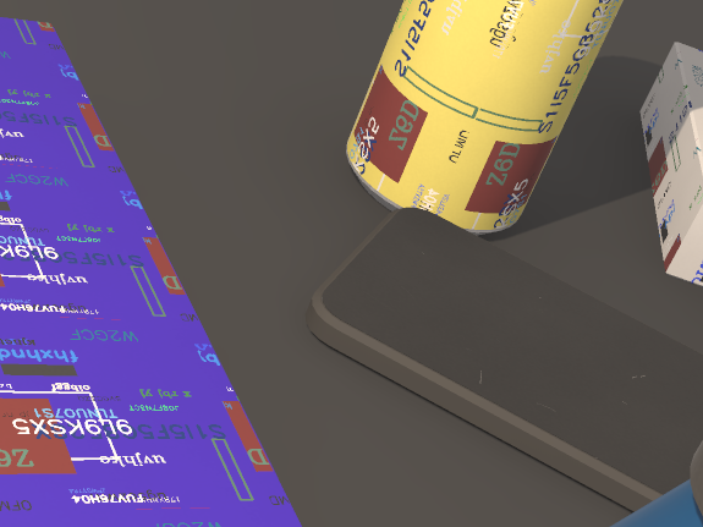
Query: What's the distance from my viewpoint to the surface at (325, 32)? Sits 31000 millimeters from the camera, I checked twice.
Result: I think there's been a mix-up: it looks like 559 millimeters, not 31000 millimeters.
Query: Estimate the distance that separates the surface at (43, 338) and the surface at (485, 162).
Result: That's roughly 158 millimeters.
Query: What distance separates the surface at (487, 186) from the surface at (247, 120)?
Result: About 73 millimeters, straight-line.
